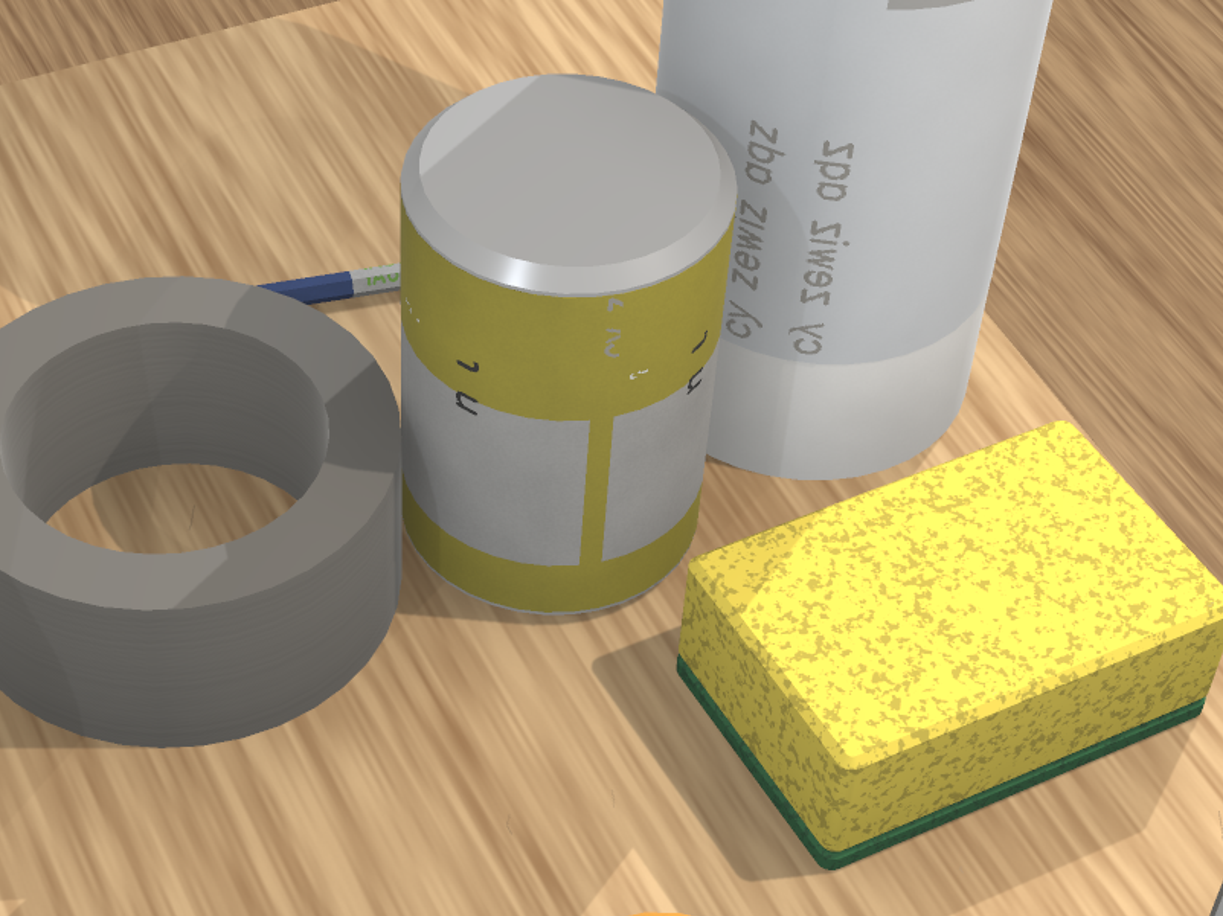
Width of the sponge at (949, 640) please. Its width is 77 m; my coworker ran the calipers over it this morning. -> Roughly 77 millimetres. The 77 m figure must have the wrong number or unit.
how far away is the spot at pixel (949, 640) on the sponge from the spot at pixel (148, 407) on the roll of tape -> About 207 millimetres, straight-line.
